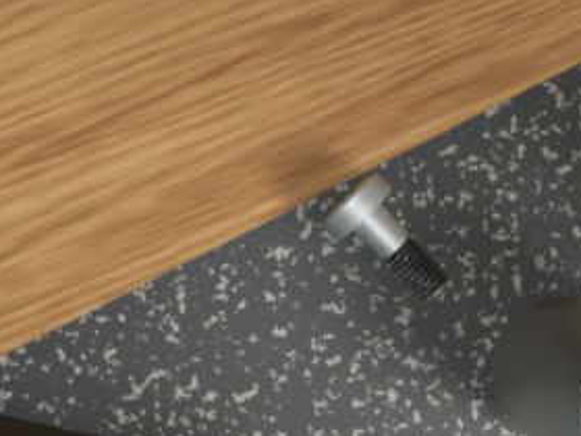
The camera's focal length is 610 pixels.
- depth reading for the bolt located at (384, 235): 29.9 cm.
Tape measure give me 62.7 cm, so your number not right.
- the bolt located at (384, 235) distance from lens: 62.7 cm.
